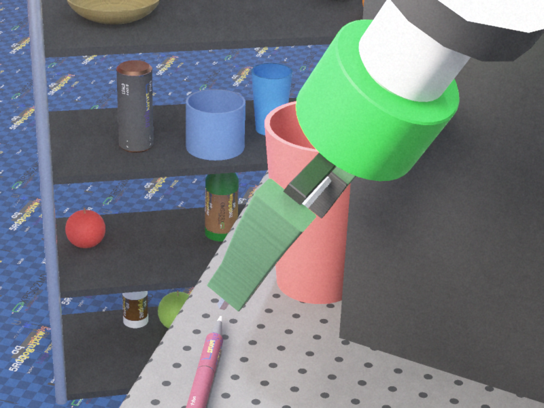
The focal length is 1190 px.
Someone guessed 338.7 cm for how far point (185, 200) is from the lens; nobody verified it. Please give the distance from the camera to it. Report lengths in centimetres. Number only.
254.8
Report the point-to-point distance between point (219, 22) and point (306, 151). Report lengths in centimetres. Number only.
110.1
